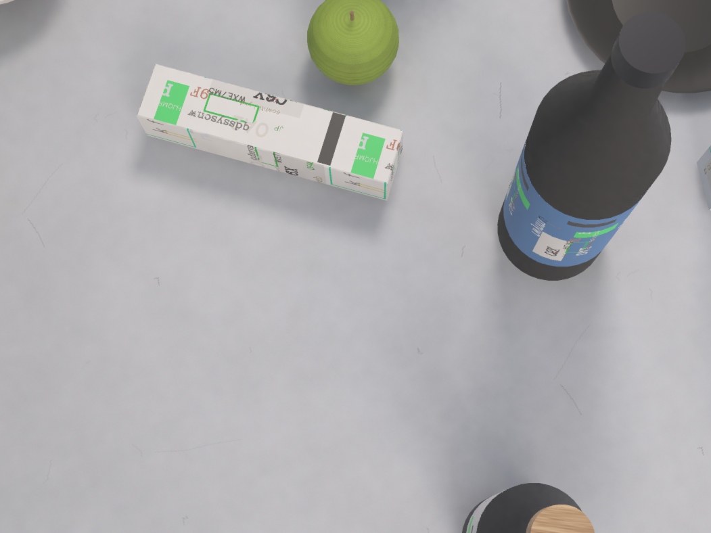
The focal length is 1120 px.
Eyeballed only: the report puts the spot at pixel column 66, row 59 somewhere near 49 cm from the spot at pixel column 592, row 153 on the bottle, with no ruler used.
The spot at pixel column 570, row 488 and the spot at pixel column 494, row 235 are 18 cm apart.
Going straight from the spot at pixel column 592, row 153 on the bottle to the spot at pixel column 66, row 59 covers 43 cm.
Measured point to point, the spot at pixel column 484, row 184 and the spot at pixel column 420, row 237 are 6 cm apart.
